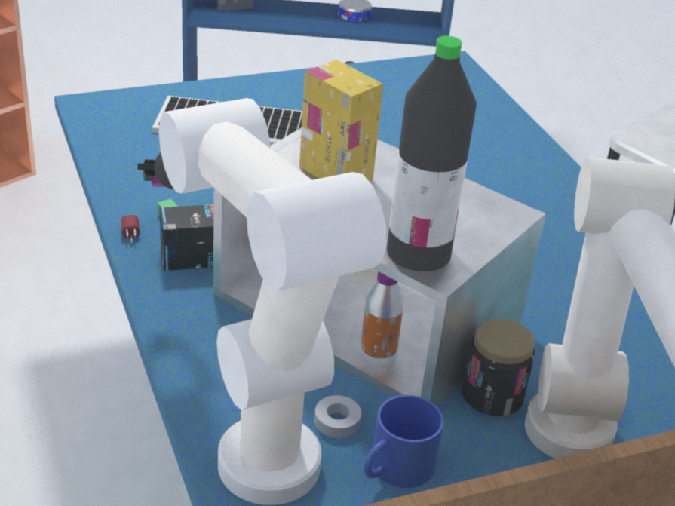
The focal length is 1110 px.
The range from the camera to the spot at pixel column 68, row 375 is 2478 mm.
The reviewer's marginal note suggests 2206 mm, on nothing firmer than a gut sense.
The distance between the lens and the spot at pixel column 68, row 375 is 2478 mm.
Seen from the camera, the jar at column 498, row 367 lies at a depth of 1506 mm.
